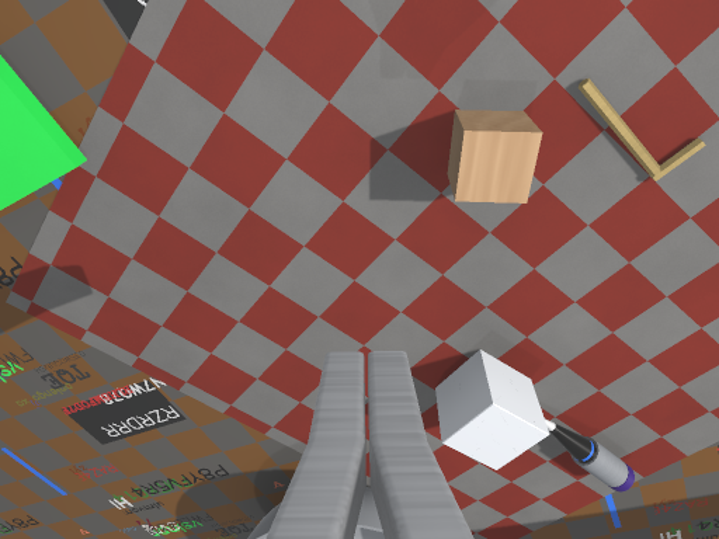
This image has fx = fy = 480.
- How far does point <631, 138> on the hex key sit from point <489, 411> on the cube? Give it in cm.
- 14.2 centimeters
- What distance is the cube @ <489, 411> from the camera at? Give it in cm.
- 24.2 centimeters
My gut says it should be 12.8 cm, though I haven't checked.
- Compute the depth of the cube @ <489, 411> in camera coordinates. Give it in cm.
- 24.2 centimeters
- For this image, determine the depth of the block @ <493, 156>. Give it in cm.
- 18 centimeters
